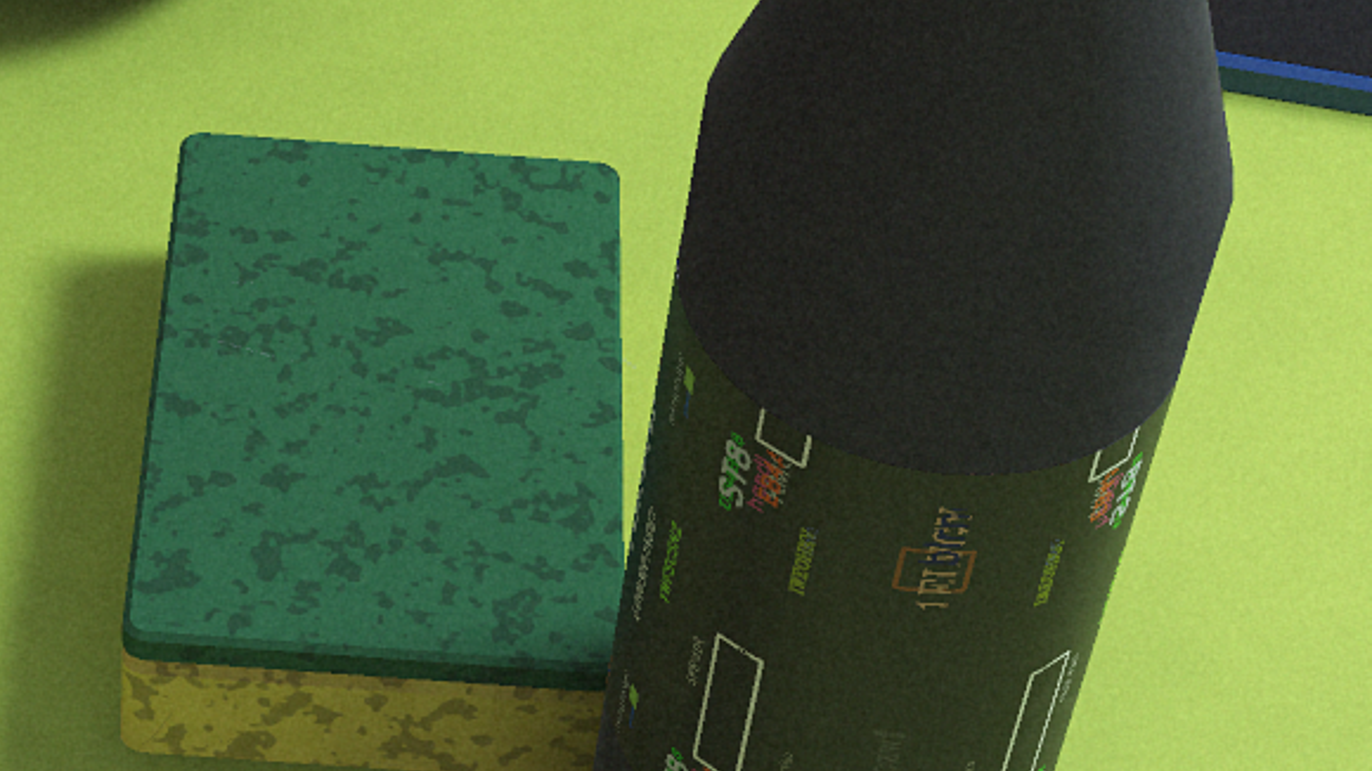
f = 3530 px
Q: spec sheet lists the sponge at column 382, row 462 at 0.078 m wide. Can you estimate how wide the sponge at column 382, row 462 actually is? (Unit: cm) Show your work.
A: Actual size ≈ 7.8 cm (given)
No estimate is needed, so the answer is 7.8 cm.
